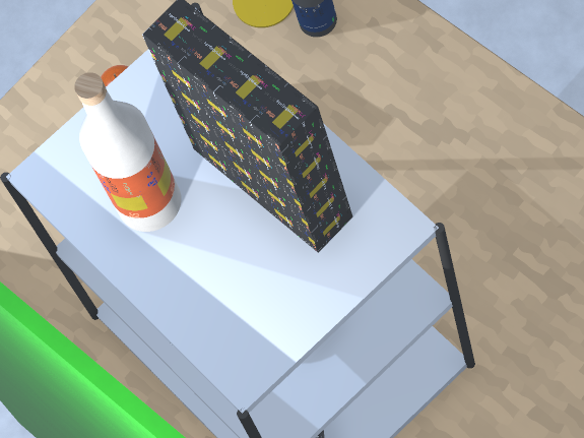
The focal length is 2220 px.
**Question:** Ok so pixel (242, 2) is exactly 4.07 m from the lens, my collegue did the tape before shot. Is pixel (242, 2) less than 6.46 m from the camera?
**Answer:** Yes.

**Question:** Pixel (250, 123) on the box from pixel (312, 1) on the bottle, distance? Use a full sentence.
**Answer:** Measured point to point, pixel (250, 123) on the box and pixel (312, 1) on the bottle are 1.04 m apart.

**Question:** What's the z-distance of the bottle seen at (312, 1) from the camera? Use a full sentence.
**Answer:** The bottle seen at (312, 1) has a depth from the camera of 3.9 m.

